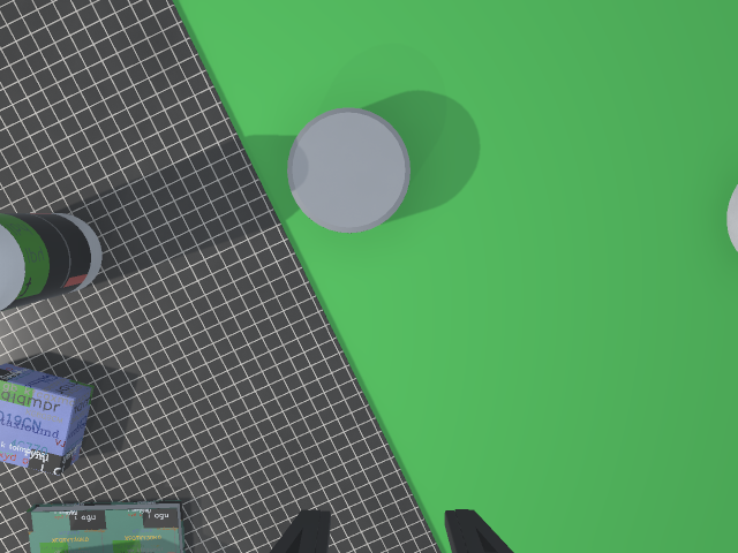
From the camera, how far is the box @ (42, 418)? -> Roughly 35 centimeters.
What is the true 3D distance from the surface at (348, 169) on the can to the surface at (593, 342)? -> About 23.7 centimeters.
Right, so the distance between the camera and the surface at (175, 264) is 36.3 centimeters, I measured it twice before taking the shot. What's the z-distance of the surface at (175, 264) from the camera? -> The camera is 36.3 centimeters from the surface at (175, 264).
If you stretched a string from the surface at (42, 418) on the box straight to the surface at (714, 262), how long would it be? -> I get 52.5 centimeters.
